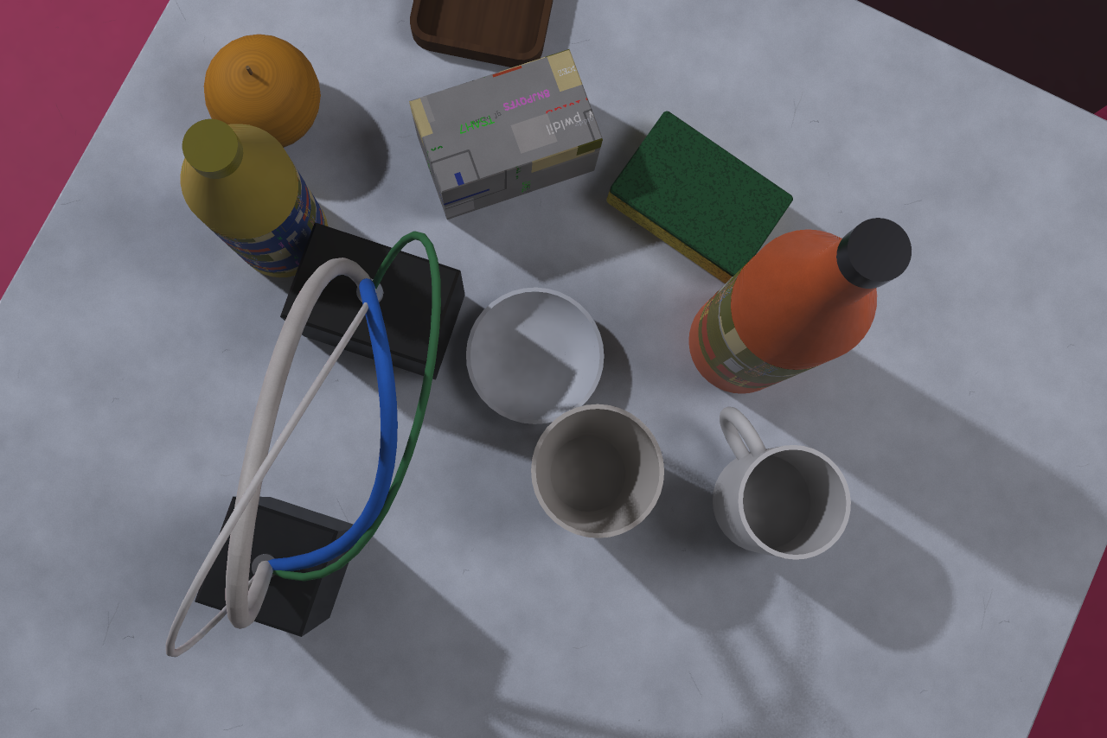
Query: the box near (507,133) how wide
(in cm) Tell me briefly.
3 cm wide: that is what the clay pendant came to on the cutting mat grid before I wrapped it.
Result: roughly 11.6 cm
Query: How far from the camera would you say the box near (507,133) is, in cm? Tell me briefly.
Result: Looks like 74.2 cm.
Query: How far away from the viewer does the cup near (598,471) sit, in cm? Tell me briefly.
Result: 78.8 cm from the camera.
